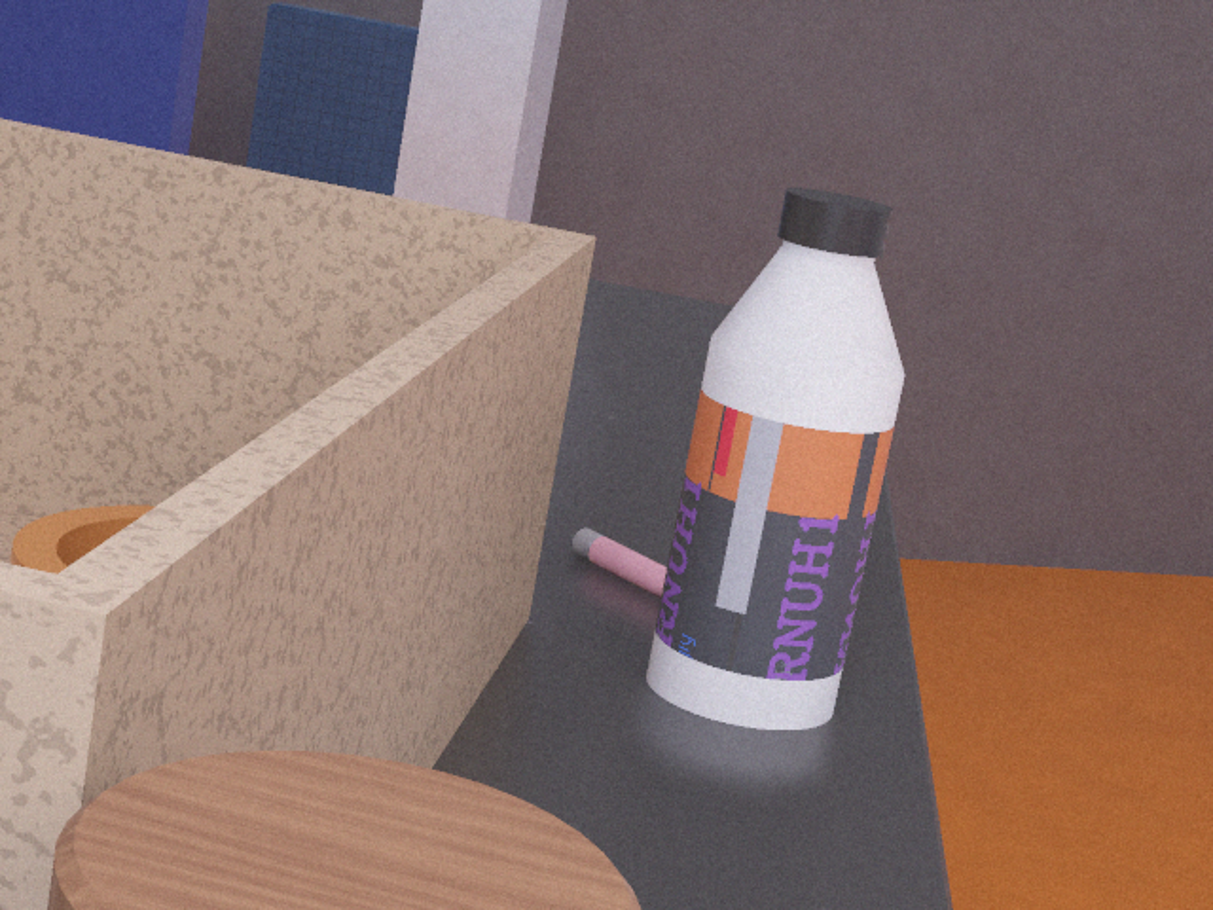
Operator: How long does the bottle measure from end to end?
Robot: 15cm
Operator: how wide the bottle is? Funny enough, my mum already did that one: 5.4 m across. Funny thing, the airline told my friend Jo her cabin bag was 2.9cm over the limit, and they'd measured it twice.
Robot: About 5.4cm, going by the photo. Is 5.4 m a typo?
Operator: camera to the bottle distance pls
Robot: 62.2cm
